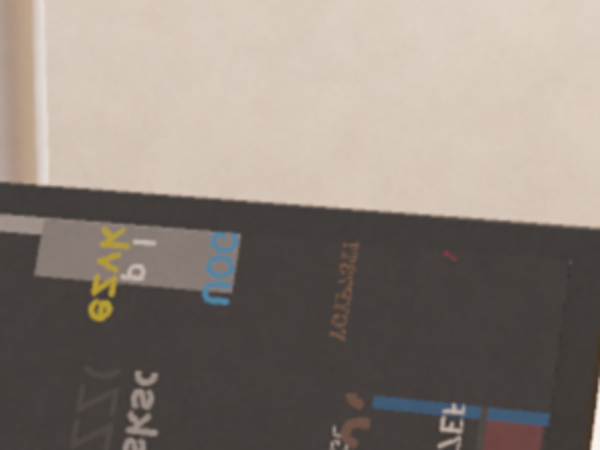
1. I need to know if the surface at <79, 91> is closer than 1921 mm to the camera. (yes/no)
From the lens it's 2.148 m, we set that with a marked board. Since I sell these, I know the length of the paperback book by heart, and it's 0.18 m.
no
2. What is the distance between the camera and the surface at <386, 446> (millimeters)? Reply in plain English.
Depth: 848 mm.
